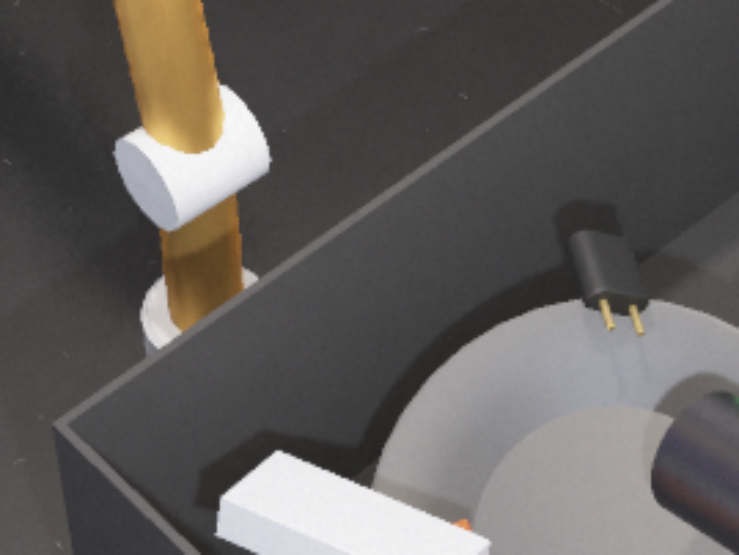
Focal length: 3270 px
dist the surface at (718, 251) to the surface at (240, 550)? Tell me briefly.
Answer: It comes to 1.1 feet.
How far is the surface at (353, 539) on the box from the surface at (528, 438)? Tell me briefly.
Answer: About 0.5 feet.
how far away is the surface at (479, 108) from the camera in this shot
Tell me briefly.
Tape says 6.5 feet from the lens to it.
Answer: No need to estimate: it's 6.5 feet.
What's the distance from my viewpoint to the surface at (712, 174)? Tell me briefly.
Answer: Depth: 6.2 feet.
